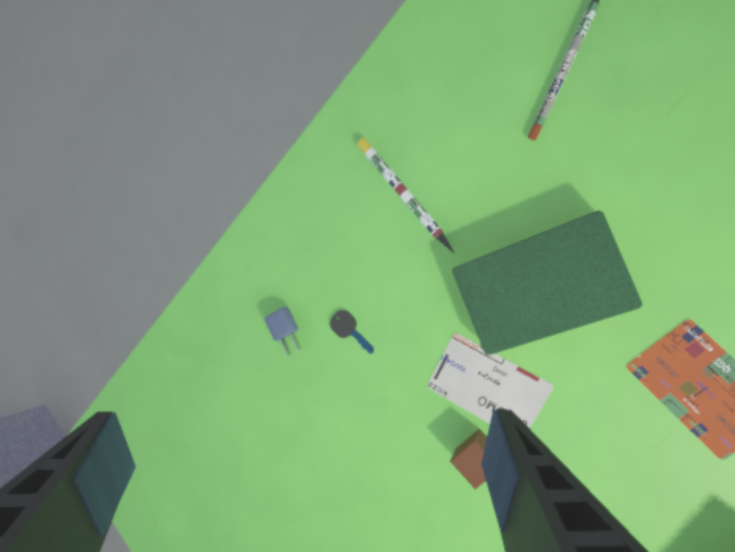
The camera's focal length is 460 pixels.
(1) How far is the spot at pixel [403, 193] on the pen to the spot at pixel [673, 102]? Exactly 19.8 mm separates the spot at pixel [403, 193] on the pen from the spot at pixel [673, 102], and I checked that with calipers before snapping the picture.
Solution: About 19.8 centimeters, going by the photo. Is 19.8 mm a typo?
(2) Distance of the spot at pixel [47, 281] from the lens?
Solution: 189.4 centimeters
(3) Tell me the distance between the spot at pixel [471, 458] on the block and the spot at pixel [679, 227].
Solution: 22.4 centimeters
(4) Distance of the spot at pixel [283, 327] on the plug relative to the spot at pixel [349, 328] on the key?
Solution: 6.3 centimeters
